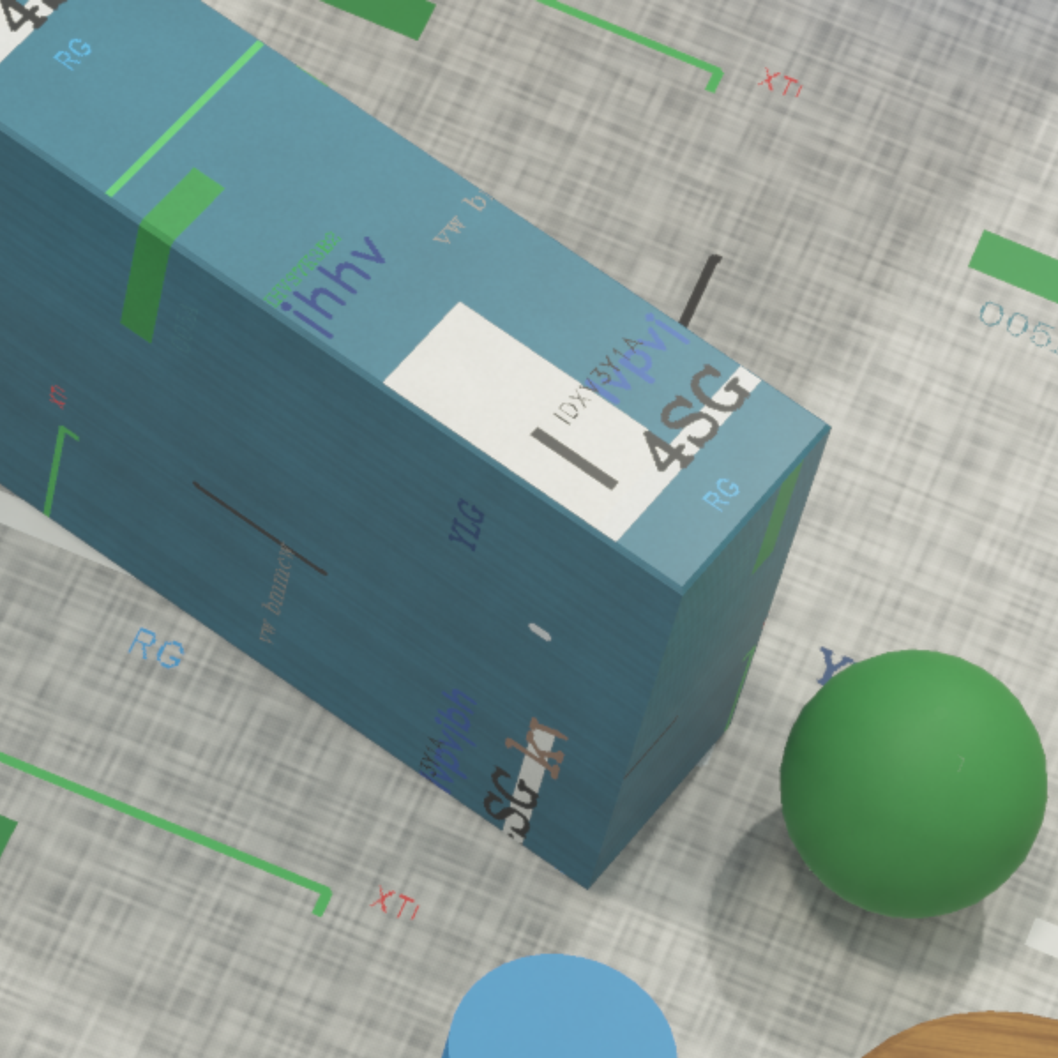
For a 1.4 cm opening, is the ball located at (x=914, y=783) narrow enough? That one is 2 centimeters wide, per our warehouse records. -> No
